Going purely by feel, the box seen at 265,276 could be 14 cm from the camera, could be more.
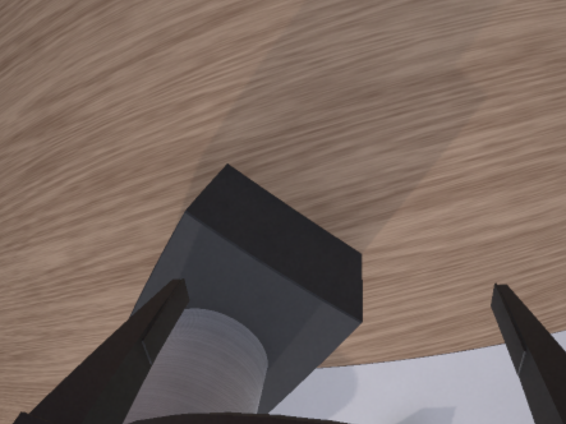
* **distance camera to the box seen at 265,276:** 19 cm
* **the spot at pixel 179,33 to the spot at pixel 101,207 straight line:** 13 cm
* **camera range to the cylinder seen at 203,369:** 17 cm
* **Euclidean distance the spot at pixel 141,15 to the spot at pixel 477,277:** 26 cm
